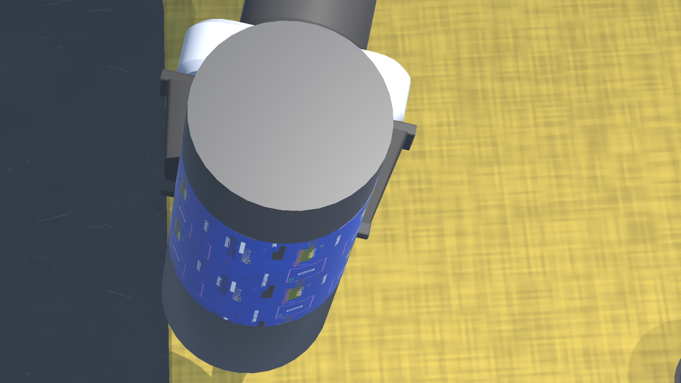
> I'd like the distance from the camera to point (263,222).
Somewhere near 938mm.
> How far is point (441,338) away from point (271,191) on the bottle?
The distance is about 456mm.
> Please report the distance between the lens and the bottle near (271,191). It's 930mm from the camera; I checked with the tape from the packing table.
Depth: 930mm.
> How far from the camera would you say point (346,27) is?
The depth is 1108mm.
